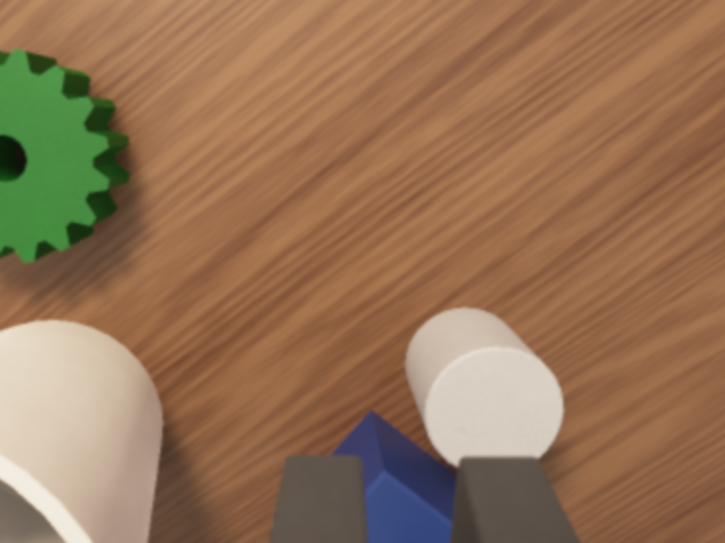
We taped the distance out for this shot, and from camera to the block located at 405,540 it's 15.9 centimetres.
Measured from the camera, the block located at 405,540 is 15.9 centimetres away.
